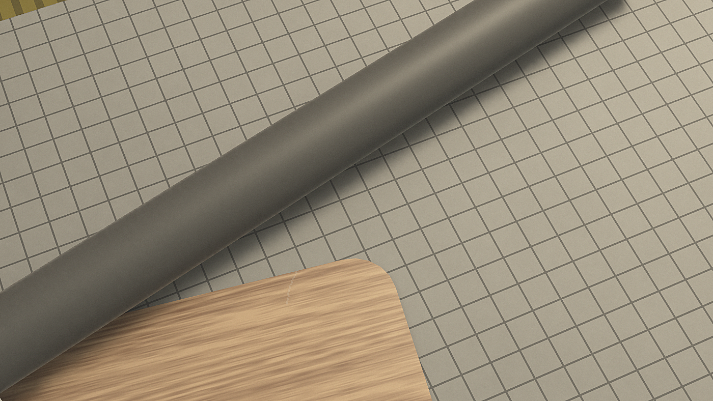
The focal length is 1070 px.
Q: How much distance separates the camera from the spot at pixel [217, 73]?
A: Depth: 37.4 cm.
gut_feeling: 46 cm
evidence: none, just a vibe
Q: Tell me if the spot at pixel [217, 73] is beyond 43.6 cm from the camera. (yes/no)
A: no
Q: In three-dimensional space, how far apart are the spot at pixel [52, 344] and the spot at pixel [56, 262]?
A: I'd say 2.4 cm.
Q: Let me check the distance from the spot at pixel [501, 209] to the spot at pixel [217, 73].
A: 11 cm
